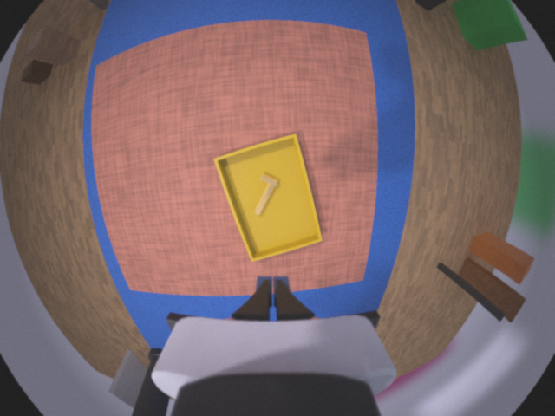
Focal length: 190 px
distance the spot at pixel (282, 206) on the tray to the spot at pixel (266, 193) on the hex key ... 0.027 metres
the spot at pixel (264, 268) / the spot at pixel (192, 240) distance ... 0.105 metres
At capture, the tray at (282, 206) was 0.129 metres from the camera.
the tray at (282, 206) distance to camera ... 0.129 metres
